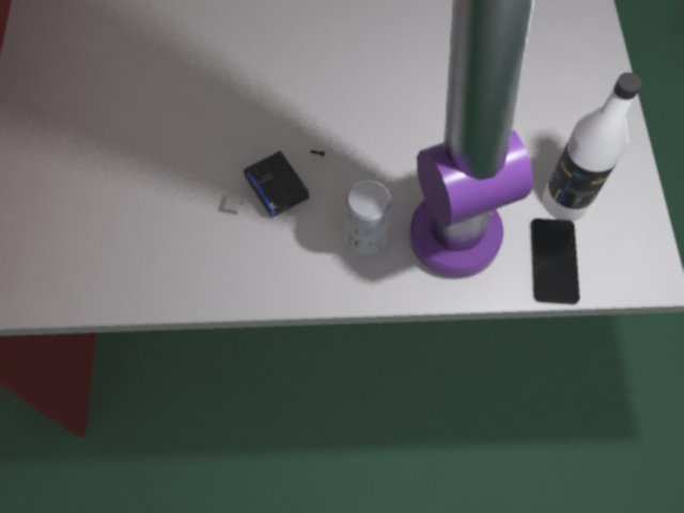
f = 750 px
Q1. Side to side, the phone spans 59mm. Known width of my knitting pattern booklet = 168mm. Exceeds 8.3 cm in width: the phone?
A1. no

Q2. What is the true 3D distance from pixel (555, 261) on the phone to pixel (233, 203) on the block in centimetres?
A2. 44.4

